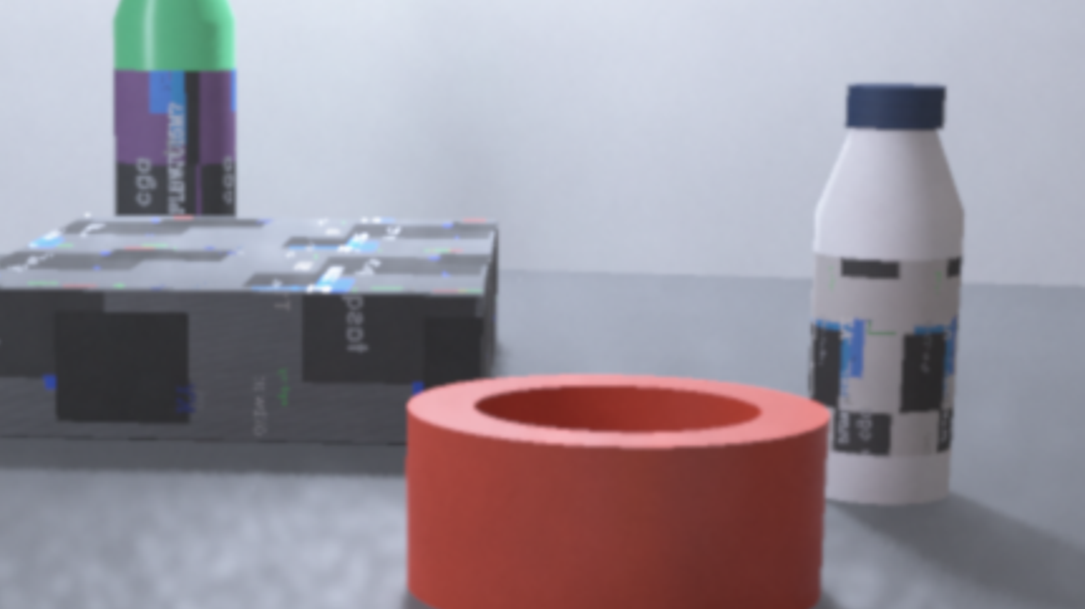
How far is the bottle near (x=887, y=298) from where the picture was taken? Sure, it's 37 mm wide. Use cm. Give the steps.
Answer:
Physical size = 3.7 cm (given)
Edge pixels: (815, 289), (960, 296)
Size in pixels = sqrt((960 - 815)^2 + (296 - 289)^2) = 145 px
Focal length ≈ 2480 px
Depth = focal length * physical size / size in pixels = 2480 * 3.7 / 145 = 63.3 cm
